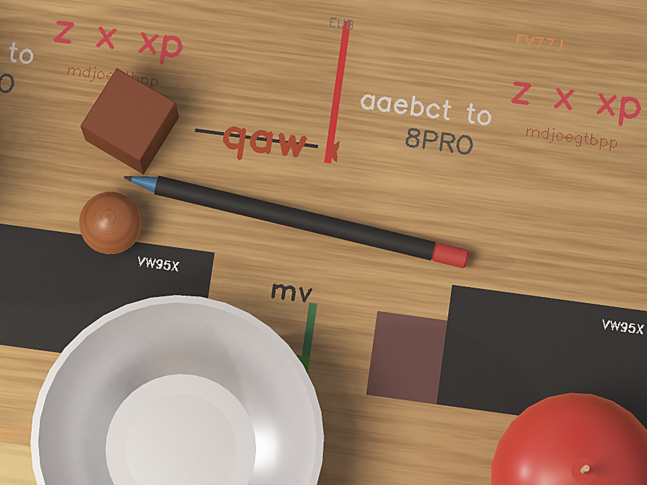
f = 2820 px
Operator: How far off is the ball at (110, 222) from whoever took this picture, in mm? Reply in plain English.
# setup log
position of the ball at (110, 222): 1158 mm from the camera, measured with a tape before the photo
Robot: The distance from the camera to the ball at (110, 222) is 1158mm.
